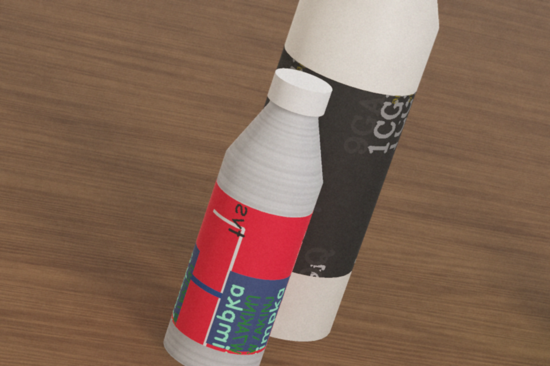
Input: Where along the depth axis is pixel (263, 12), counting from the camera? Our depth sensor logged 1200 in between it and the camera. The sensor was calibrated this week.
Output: Roughly 70 in. The 1200 in figure must have the wrong number or unit.
